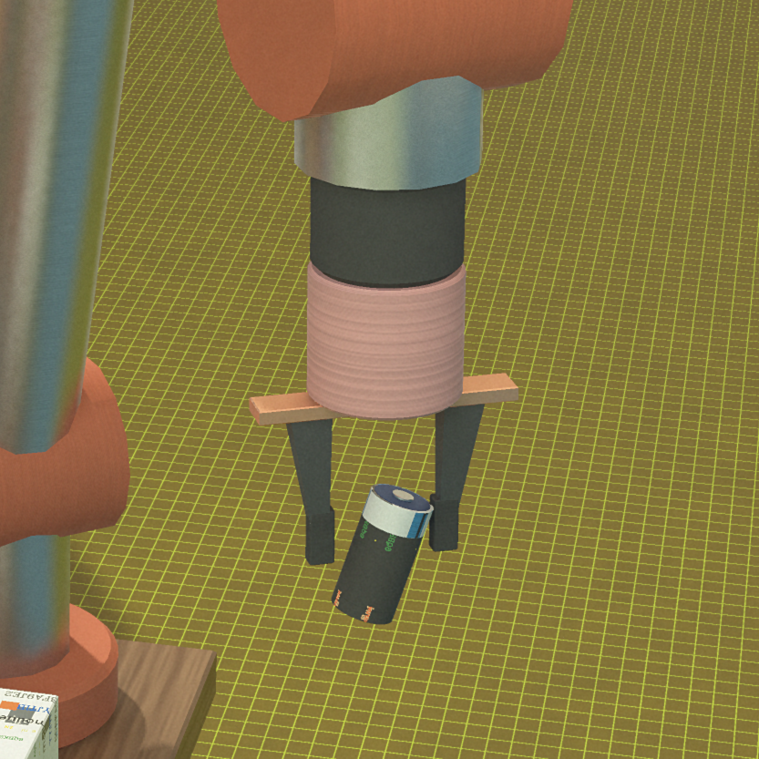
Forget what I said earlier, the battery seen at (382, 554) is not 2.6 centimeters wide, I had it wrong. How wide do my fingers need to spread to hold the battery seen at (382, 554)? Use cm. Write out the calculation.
Distance from the camera ≈ 119.9 cm
Opposite edges: (350, 543), (412, 565)
Apparent size = √((412 - 350)² + (565 - 543)²) = 66 px
Focal length ≈ 3040 px
Real size = distance from the camera × apparent size / focal length = 119.9 × 66 / 3040 = 2.6 cm
